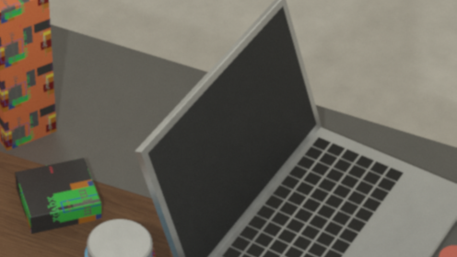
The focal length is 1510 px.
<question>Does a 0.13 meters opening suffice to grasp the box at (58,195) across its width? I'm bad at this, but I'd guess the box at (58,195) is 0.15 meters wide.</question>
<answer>Yep.</answer>
